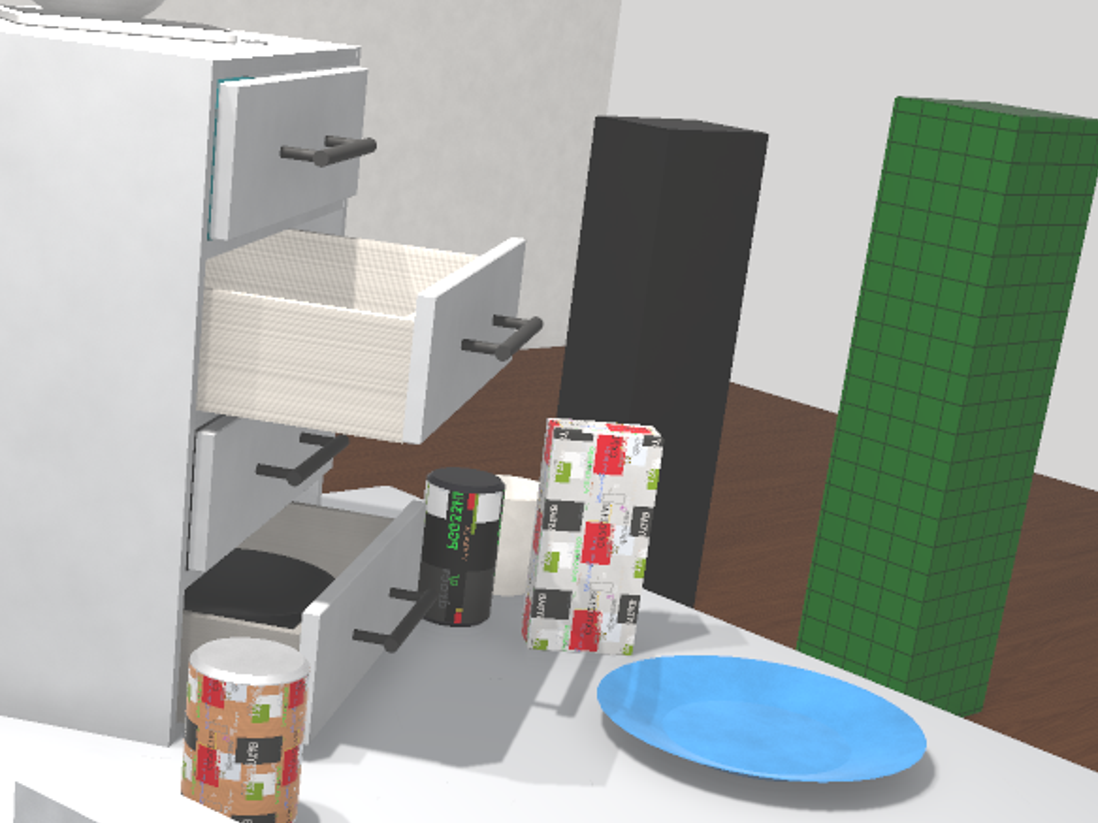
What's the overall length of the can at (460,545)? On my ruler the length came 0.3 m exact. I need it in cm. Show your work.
True size = 30.0 cm (your figure)
So the length is 30.0 cm.
